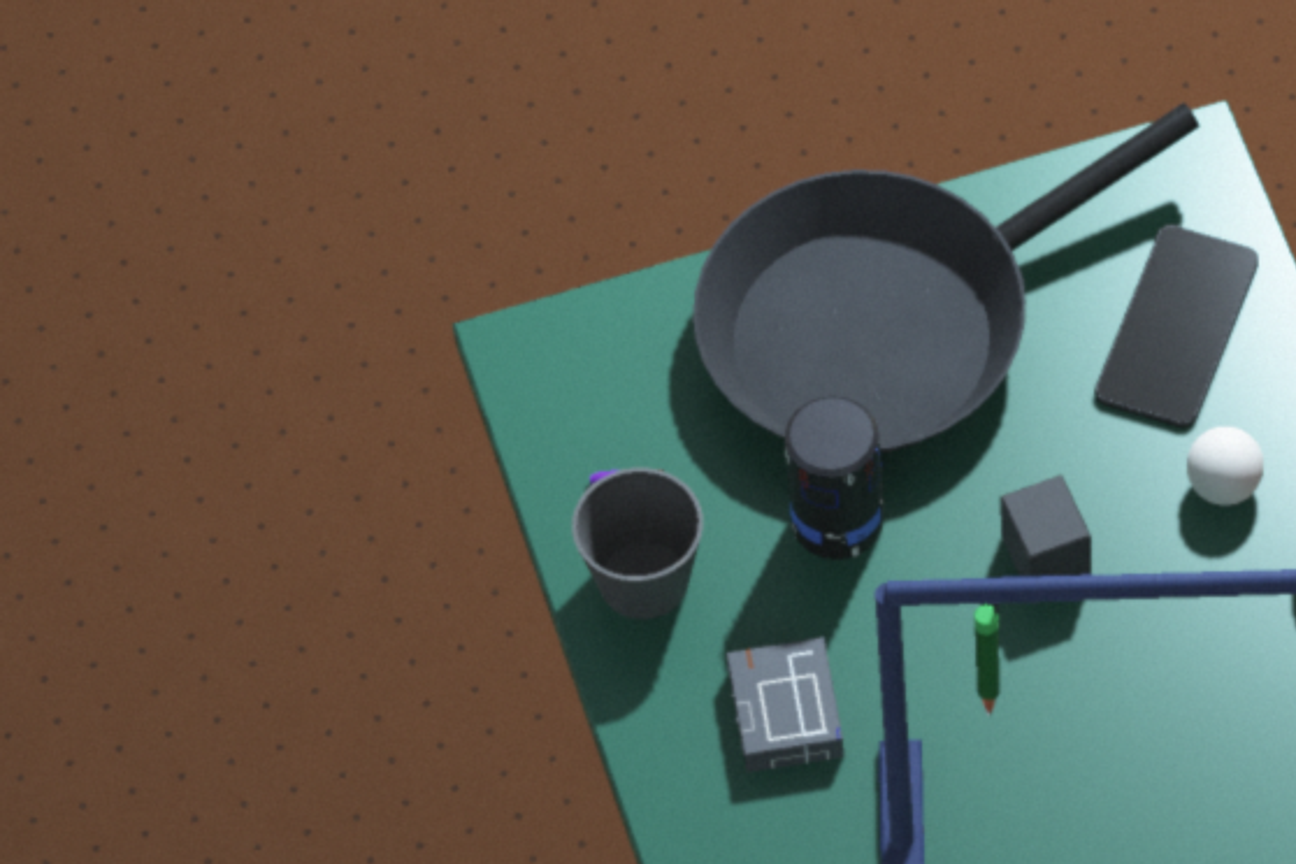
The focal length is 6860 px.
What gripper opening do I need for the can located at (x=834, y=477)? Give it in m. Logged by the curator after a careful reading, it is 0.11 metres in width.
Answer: 0.11
